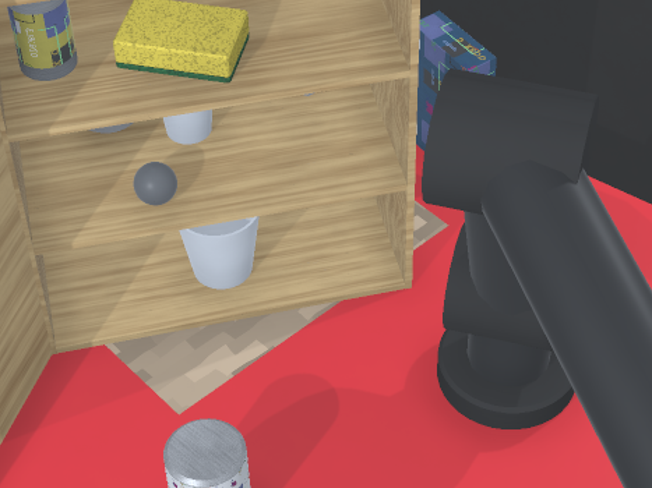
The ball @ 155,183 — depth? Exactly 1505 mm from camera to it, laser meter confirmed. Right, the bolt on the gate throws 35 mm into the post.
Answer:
1505 mm
